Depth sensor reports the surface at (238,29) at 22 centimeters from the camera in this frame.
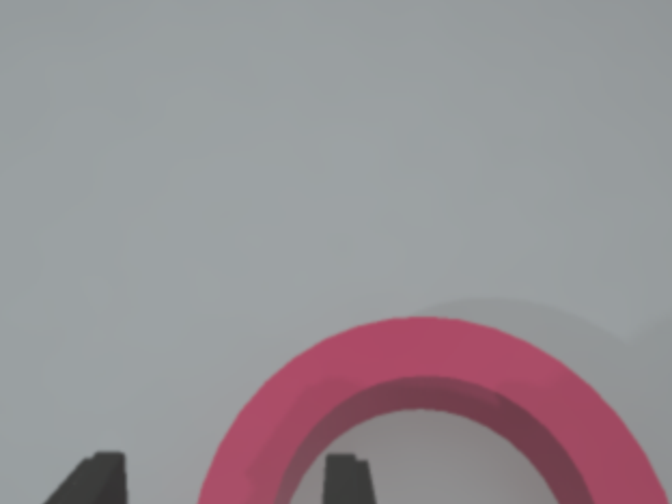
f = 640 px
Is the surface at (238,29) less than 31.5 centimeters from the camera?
Yes
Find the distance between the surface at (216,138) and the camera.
Around 19 centimeters
